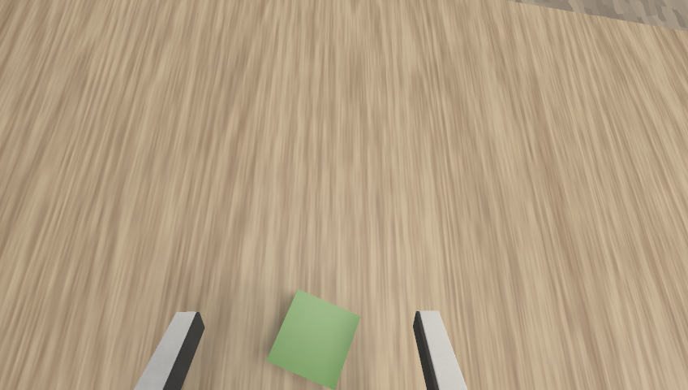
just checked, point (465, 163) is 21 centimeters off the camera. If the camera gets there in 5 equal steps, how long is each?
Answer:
4.2 centimeters.
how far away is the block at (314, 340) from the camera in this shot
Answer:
13.2 centimeters.
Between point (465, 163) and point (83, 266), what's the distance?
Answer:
21.9 centimeters.
